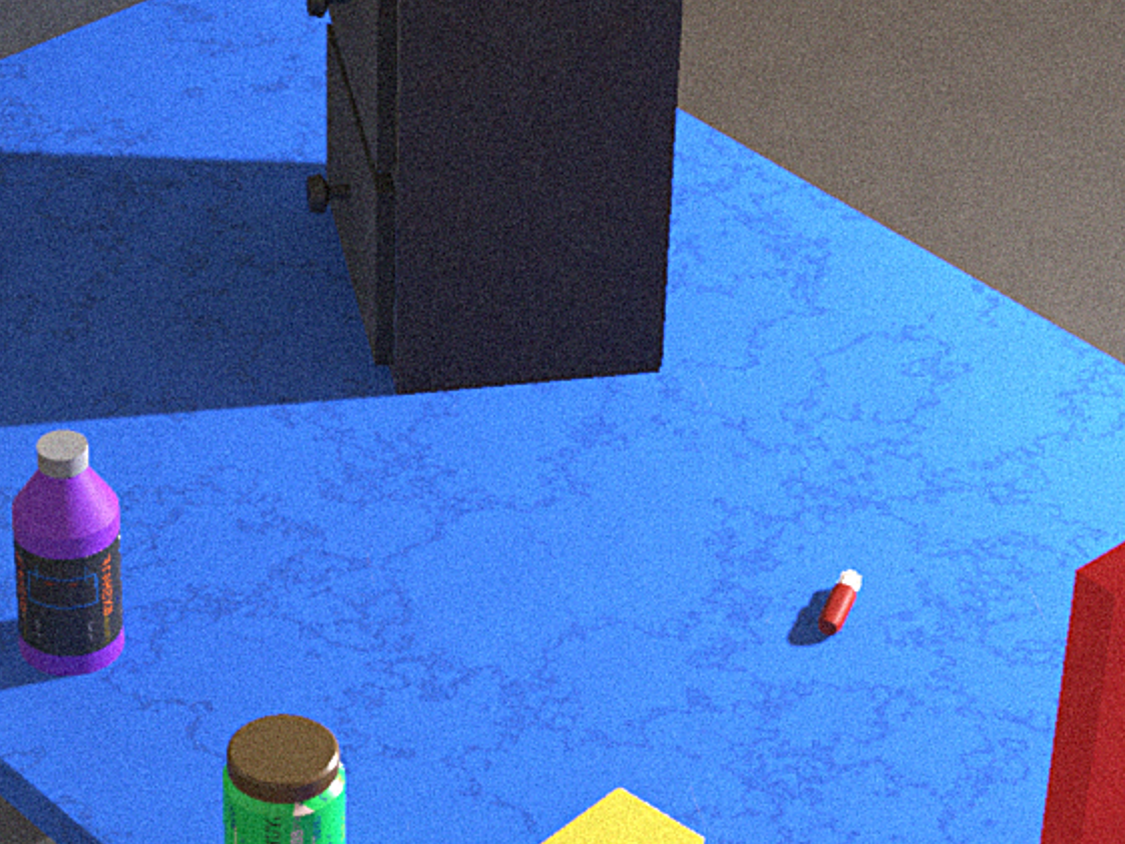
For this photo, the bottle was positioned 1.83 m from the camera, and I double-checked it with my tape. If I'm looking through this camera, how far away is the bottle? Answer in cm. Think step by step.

Depth: about 183.0 cm (from the question)
No estimate is needed, so the answer is 183.0 cm.
